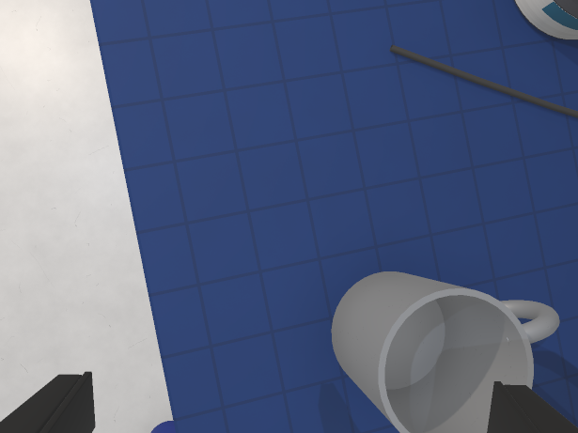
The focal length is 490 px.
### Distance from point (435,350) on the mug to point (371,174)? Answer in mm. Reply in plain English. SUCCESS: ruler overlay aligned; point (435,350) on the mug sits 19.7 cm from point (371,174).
As the crow flies, point (435,350) on the mug to point (371,174) is 197 millimeters.

